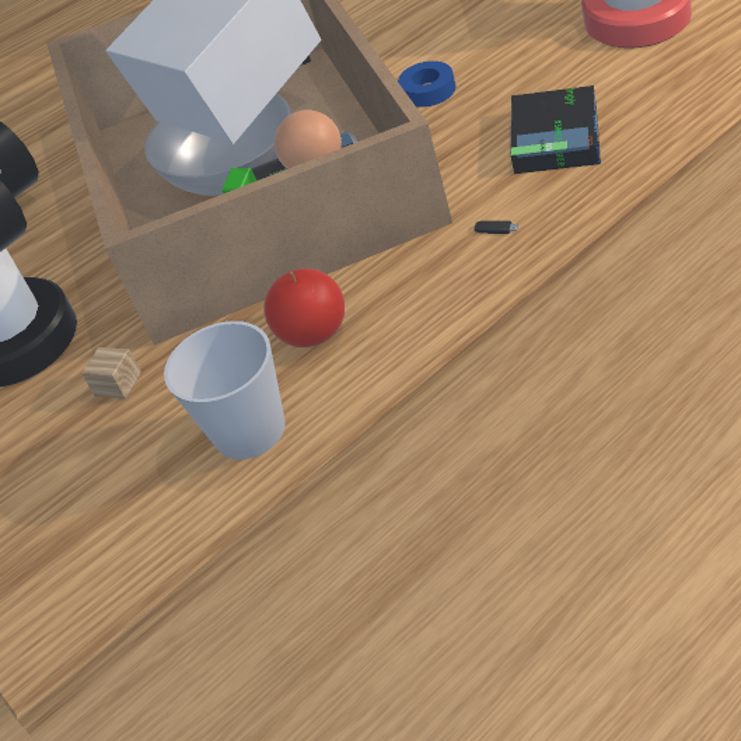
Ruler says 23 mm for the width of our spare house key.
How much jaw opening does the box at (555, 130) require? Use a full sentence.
Edge to edge, the box at (555, 130) spans 87 mm.
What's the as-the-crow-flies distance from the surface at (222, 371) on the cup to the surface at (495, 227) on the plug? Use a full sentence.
The 3D distance between the surface at (222, 371) on the cup and the surface at (495, 227) on the plug comes to 293 mm.
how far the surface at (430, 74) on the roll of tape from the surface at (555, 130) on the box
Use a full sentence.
In the real scene, the surface at (430, 74) on the roll of tape and the surface at (555, 130) on the box are separated by 208 mm, point to point.
